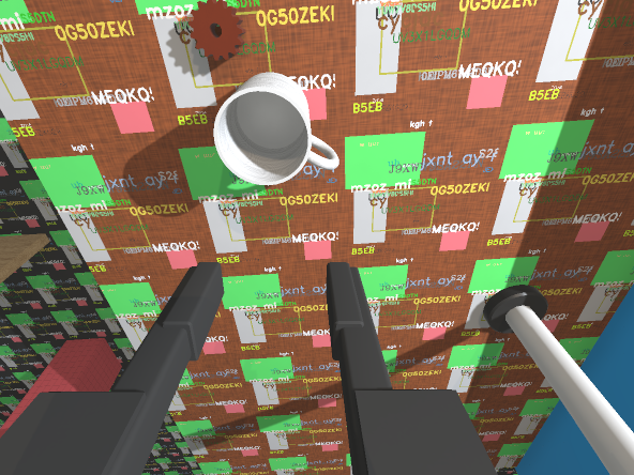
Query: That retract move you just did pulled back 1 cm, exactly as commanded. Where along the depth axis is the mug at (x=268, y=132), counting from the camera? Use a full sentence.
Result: Relative to the camera, the mug at (x=268, y=132) sits at a depth of 35.6 cm.
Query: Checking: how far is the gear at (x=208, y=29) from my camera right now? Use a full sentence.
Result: The gear at (x=208, y=29) sits 28.8 cm from the camera.
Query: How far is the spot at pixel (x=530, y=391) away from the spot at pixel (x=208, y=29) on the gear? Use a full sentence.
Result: The straight-line distance between the spot at pixel (x=208, y=29) on the gear and the spot at pixel (x=530, y=391) is 81.6 cm.
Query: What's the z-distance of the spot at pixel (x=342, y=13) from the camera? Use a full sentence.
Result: The distance between the lens and the spot at pixel (x=342, y=13) is 30.6 cm.
